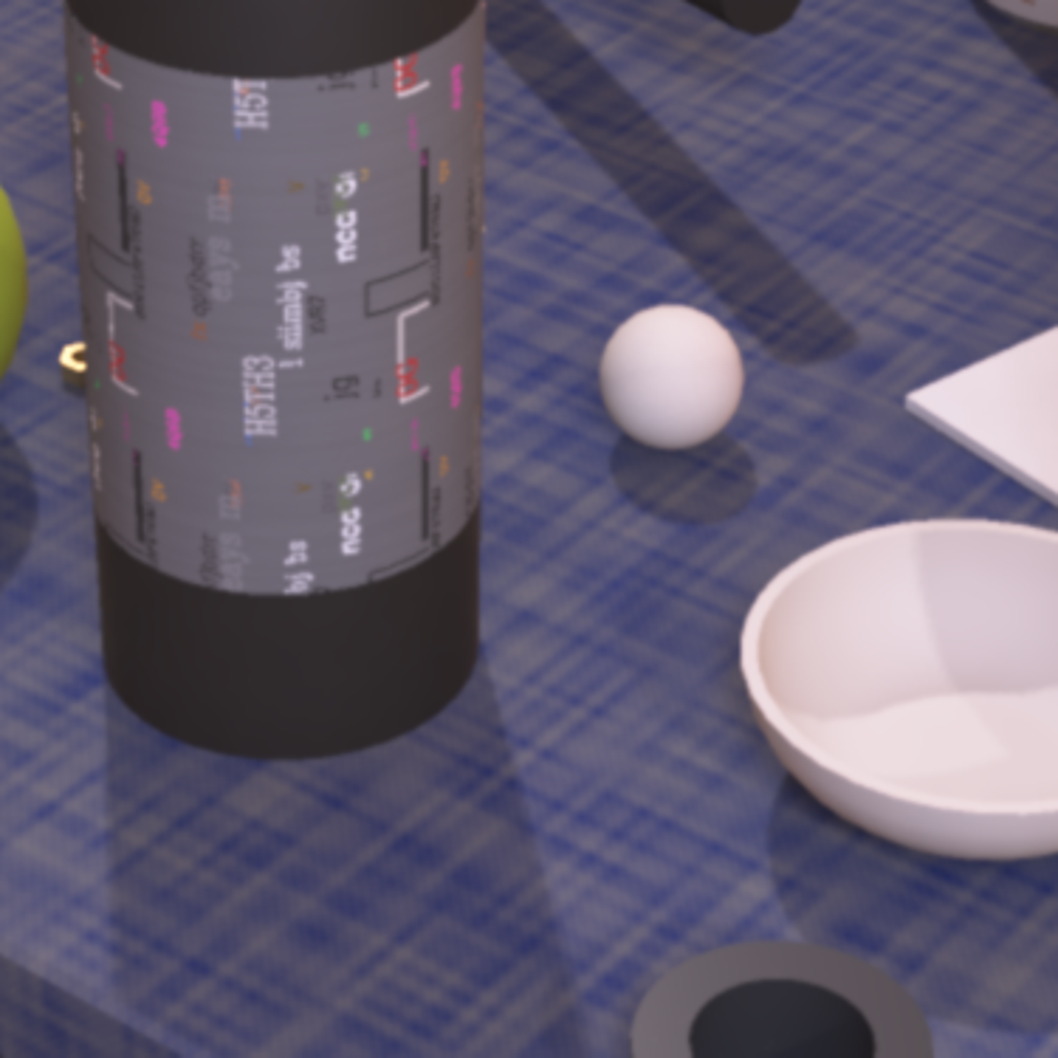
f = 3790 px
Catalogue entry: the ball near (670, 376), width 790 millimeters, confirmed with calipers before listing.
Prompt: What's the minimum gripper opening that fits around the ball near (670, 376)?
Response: Roughly 30 millimeters. The 790 millimeters figure must have the wrong number or unit.

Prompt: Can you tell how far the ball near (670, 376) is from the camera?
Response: About 811 millimeters

